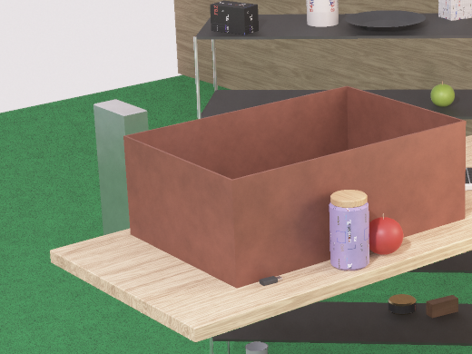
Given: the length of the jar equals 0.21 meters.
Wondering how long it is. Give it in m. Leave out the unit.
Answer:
0.21
